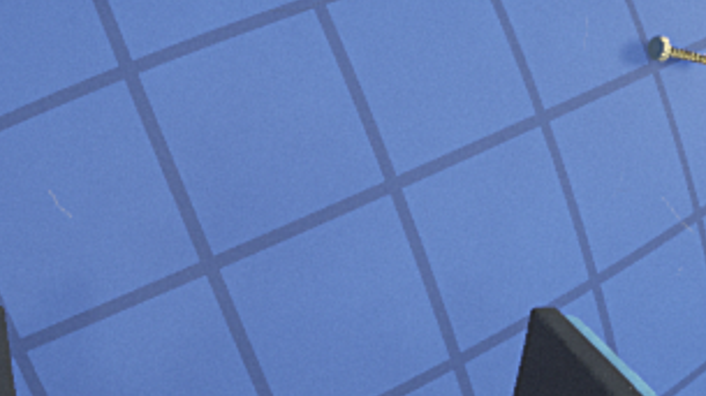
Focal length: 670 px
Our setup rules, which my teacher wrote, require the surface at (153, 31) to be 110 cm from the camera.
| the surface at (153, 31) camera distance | 18.1 cm |
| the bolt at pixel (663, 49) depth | 23.1 cm |
